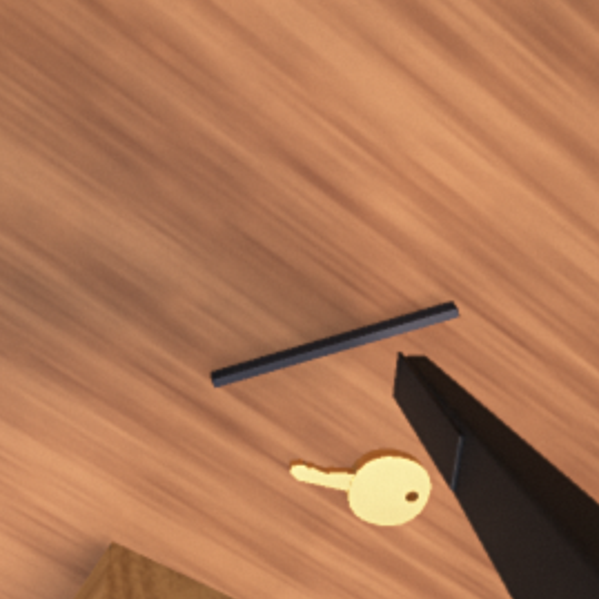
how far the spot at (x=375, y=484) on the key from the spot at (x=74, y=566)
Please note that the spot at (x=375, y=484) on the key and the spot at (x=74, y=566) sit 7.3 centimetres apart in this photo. 7.3 centimetres
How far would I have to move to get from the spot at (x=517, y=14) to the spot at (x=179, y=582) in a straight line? ~14 centimetres
